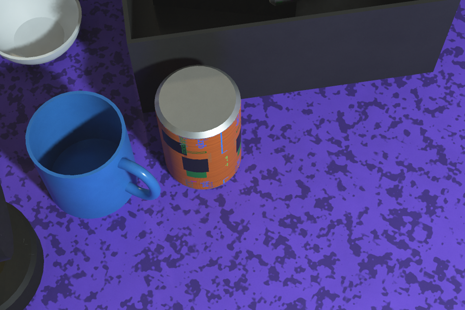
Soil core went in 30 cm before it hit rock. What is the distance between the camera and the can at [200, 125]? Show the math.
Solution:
True span ≈ 7.2 cm
Endpoints: (158, 127), (240, 127)
Span in pixels = 240 - 158 = 82 px
Focal length ≈ 790 px
Distance = focal length × true span / span in pixels = 790 × 7.2 / 82 = 69.4 cm
